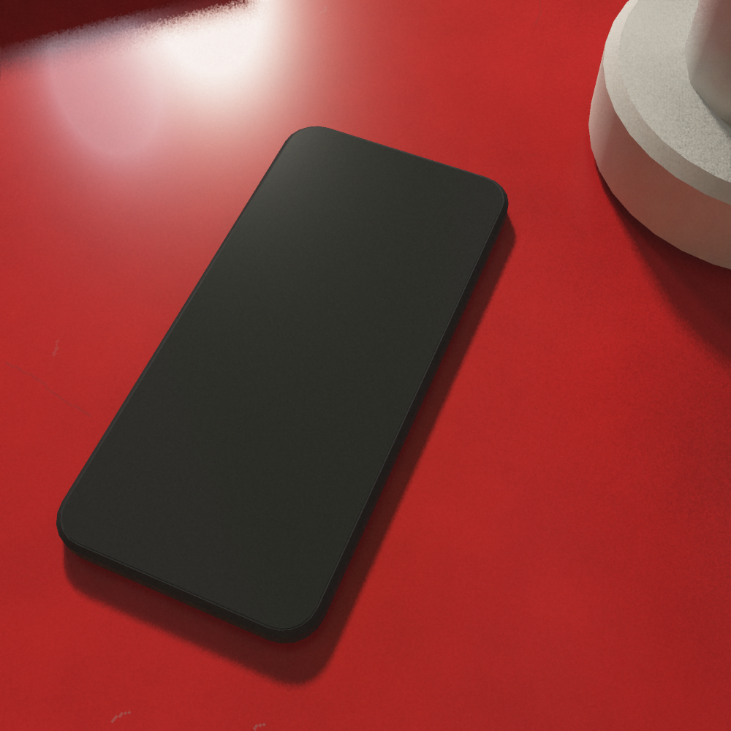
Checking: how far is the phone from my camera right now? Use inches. 11.3
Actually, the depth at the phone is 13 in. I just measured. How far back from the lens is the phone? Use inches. 13
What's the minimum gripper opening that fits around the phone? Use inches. 3.5
